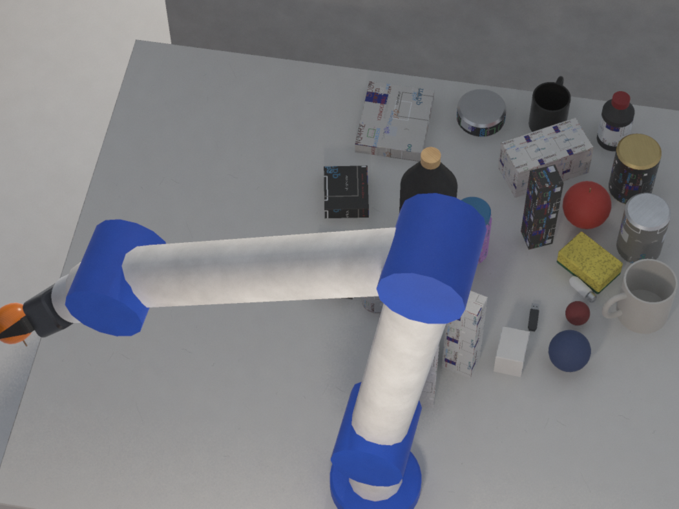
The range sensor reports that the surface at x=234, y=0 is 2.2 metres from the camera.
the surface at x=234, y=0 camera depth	2.2 metres
